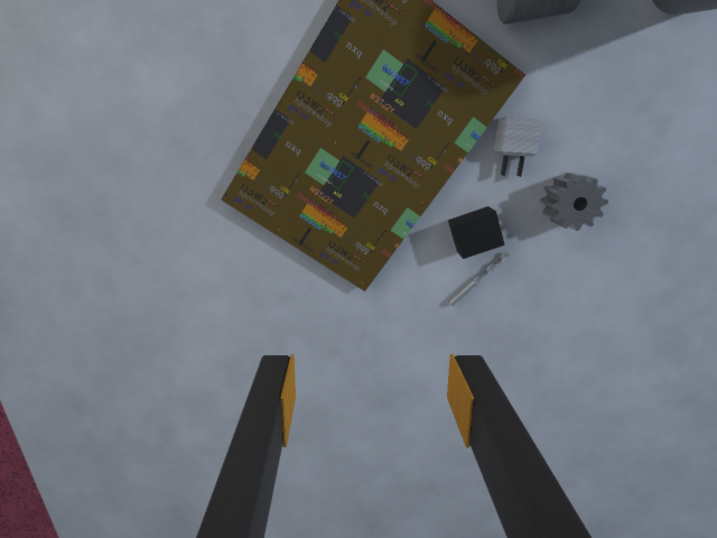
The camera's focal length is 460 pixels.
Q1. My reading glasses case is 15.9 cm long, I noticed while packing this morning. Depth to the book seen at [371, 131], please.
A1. approx. 34.7 cm

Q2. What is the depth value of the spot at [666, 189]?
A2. approx. 37.9 cm

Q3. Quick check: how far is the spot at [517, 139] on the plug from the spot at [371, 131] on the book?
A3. approx. 10.8 cm

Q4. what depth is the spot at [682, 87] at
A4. approx. 35.4 cm

